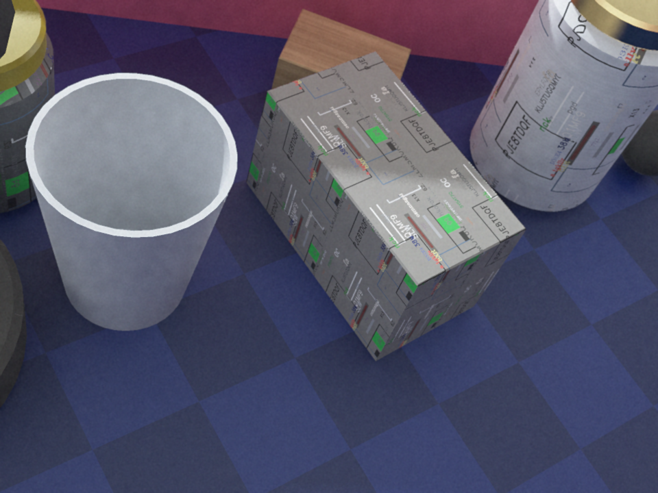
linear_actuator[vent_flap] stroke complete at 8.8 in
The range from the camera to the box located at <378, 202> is 17.3 in.
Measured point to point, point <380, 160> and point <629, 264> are 7.3 in apart.
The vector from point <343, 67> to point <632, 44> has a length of 5.5 in.
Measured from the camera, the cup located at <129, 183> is 18.2 in away.
